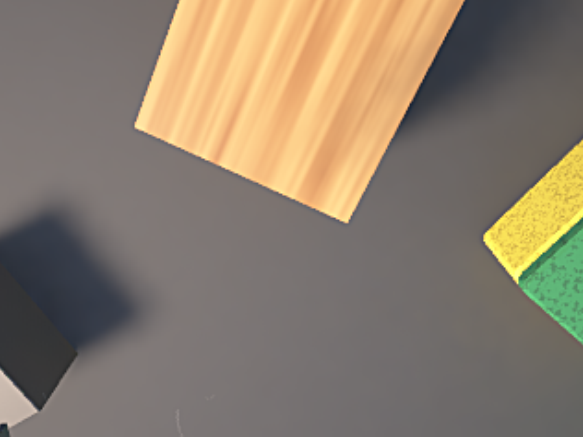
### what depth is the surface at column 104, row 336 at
approximately 0.202m

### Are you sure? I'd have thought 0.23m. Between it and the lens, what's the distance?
approximately 0.202m

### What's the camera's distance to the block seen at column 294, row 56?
approximately 0.126m

